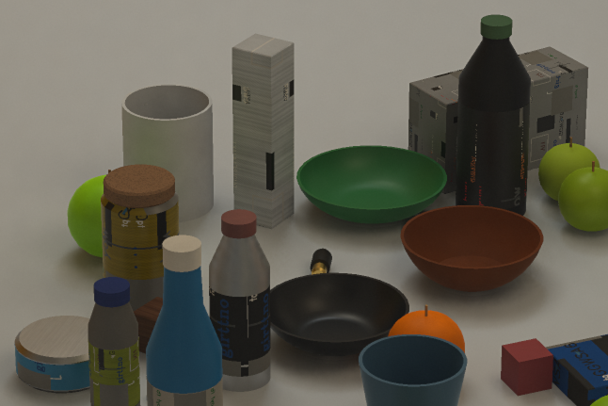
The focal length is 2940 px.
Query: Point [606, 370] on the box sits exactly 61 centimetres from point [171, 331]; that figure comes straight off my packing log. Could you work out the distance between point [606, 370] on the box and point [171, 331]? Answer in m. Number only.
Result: 0.61
